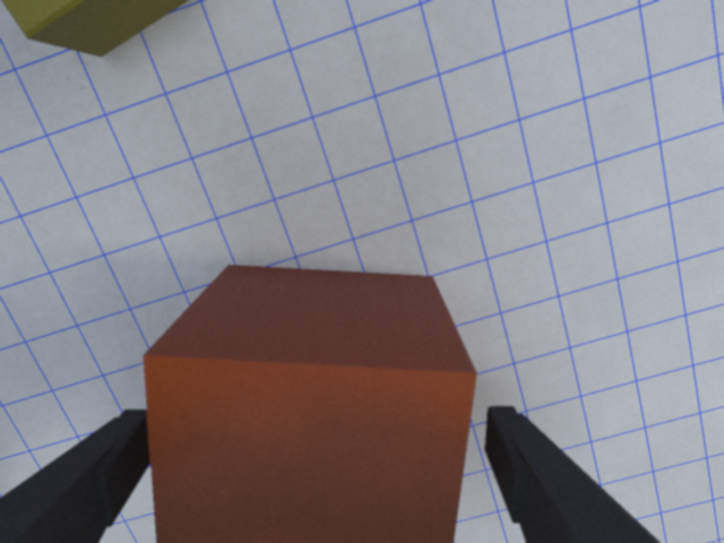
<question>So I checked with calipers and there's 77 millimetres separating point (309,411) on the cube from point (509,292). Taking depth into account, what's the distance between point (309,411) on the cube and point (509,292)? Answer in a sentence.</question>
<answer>A string stretched from point (309,411) on the cube to point (509,292) would measure 77 millimetres.</answer>
